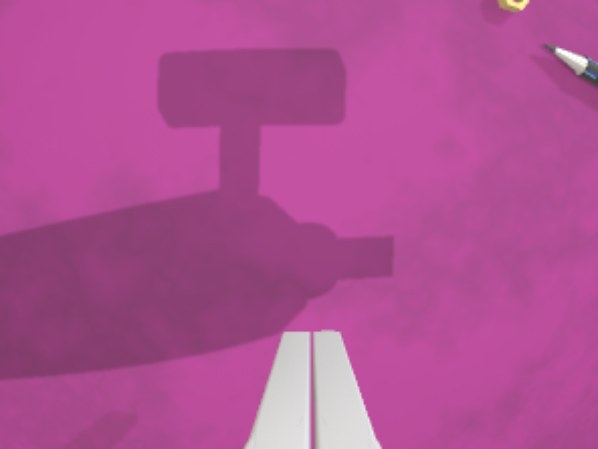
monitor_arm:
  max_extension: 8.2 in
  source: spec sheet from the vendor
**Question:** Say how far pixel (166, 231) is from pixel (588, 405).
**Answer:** about 10.2 in

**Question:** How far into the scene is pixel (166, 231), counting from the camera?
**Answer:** about 6.5 in

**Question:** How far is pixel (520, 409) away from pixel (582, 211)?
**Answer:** about 4.5 in

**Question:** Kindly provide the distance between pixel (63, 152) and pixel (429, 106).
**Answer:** about 5.8 in

